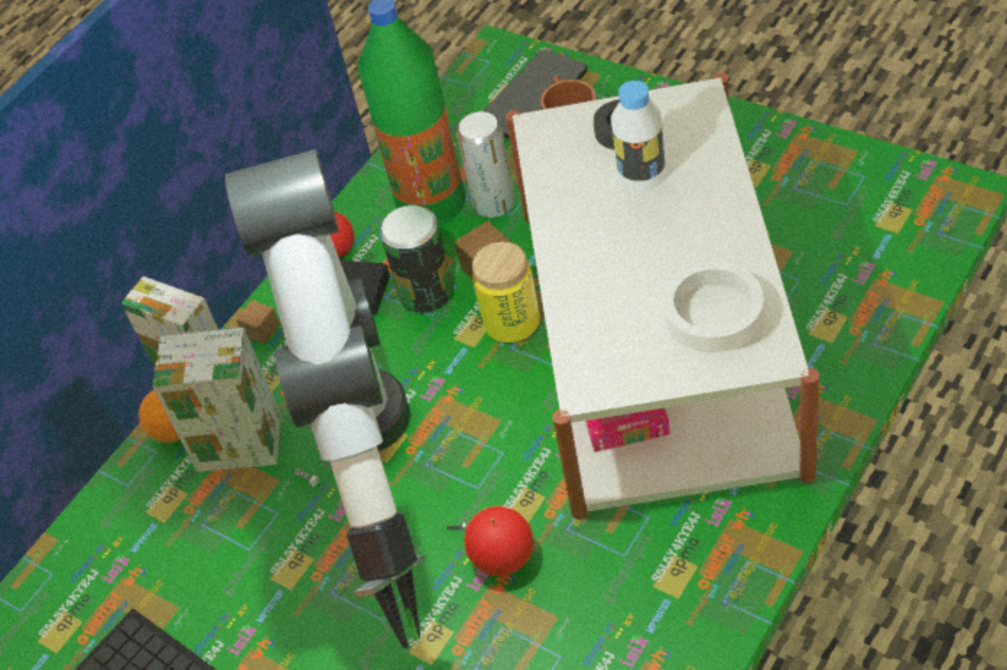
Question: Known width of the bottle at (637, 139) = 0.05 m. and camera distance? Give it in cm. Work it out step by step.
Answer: Real size ≈ 5.0 cm (from the question)
Edge pixels: (614, 138), (662, 133)
Apparent size = sqrt((662 - 614)^2 + (138 - 133)^2) = 48 px
Focal length ≈ 1520 px
Depth = focal length * real size / apparent size = 1520 * 5.0 / 48 = 158.3 cm
